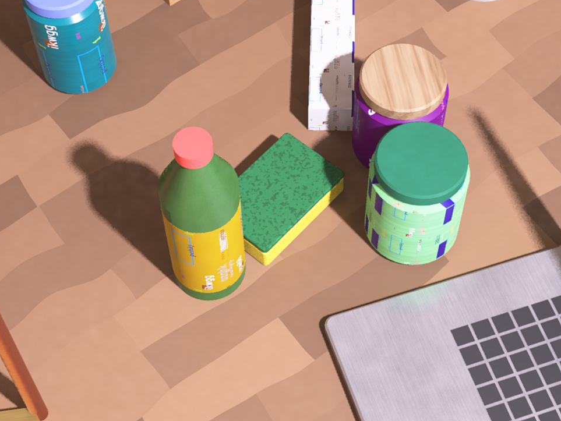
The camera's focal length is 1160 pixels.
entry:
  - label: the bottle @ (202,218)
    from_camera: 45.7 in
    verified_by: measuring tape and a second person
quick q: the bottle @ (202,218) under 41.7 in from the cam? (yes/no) no
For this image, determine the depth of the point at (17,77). Depth: 58.4 in.
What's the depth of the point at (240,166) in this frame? That's 55.4 in.
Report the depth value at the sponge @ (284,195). That's 52.7 in.
